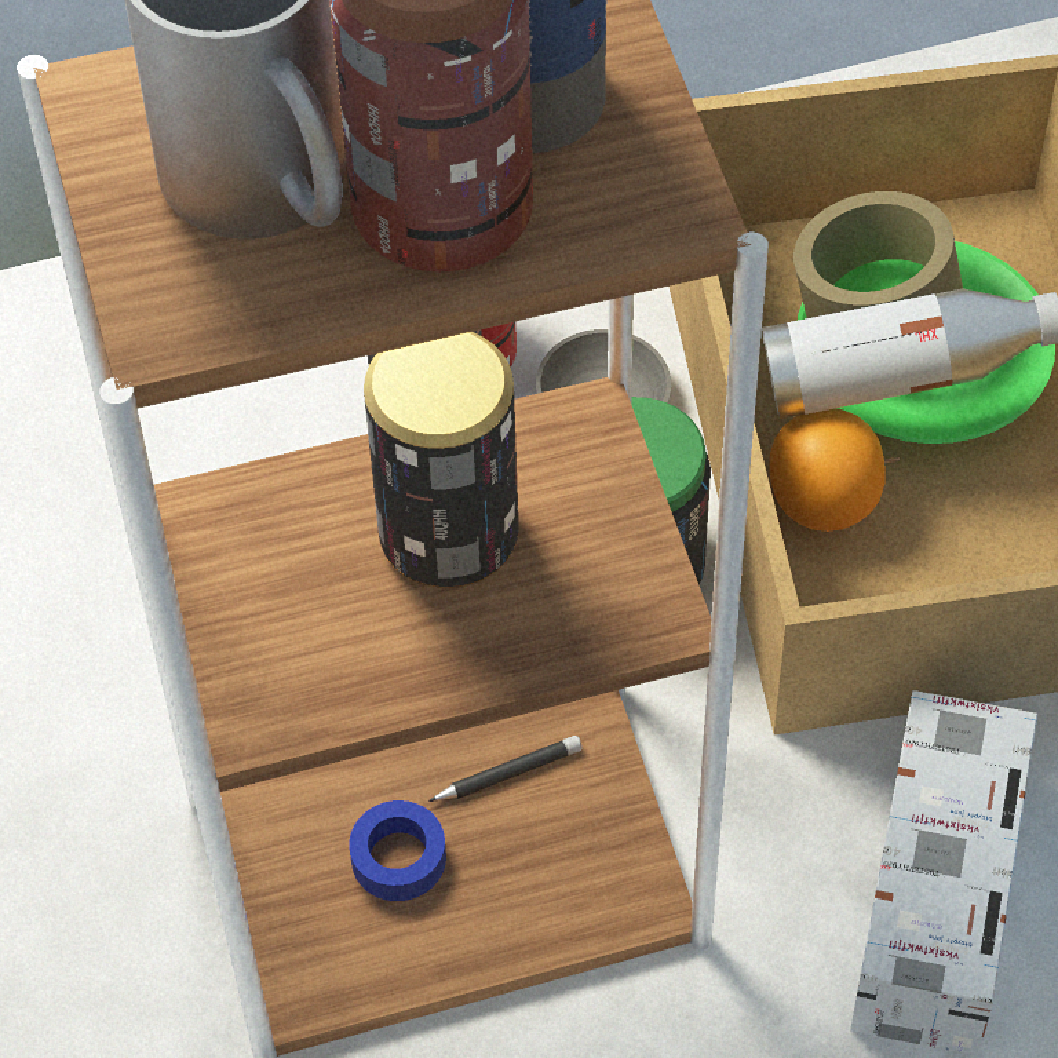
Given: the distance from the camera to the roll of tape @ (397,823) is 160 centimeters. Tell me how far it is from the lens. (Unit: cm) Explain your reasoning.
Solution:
Depth = 160.0 cm, as given
There's nothing to calculate: the depth is 160.0 cm.
